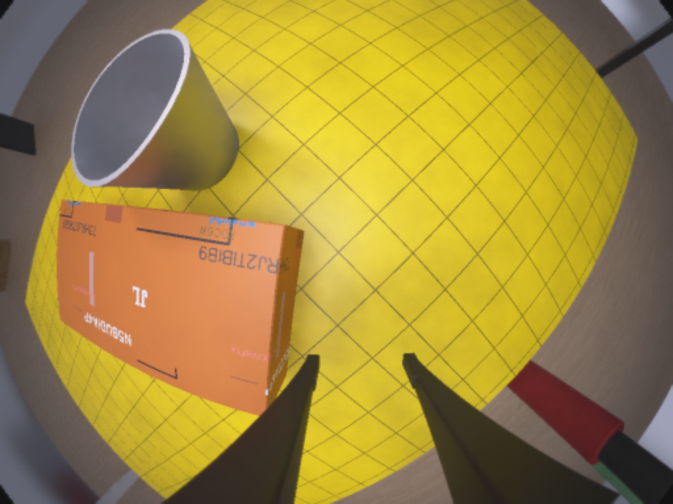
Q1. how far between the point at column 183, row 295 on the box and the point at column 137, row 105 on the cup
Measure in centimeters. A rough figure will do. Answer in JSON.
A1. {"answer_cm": 13}

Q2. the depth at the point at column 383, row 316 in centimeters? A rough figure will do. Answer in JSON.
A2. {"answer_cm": 17}

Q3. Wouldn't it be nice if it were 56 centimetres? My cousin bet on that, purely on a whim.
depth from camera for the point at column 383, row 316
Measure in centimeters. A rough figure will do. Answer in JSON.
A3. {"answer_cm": 17}

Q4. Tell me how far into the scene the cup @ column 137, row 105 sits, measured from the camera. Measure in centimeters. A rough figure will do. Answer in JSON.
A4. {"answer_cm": 11}

